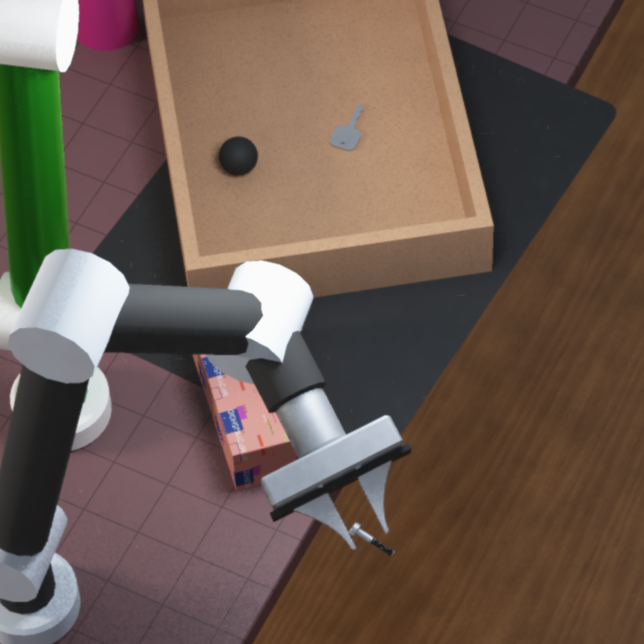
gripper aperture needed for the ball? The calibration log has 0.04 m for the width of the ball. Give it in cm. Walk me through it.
True size ≈ 4.0 cm (as stated)
So the width is 4.0 cm.
